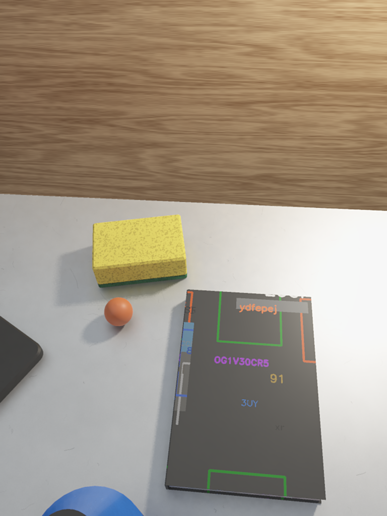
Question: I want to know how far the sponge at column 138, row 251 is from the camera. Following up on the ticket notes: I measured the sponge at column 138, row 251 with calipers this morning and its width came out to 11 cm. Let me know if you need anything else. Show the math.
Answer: True span ≈ 11.0 cm, as given
Edges: (92, 256), (184, 245)
Span in pixels = √((184 - 92)² + (256 - 245)²) = 93 px
Focal length ≈ 460 px
Distance = focal length · true span / span in pixels = 460 · 11.0 / 93 = 54.4 cm
